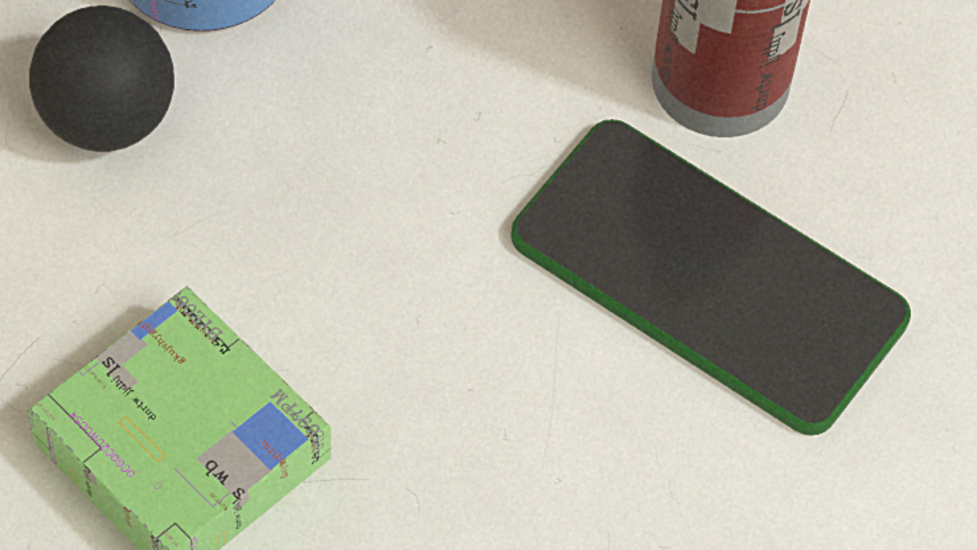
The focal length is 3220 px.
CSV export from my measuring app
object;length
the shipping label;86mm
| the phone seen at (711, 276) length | 147mm |
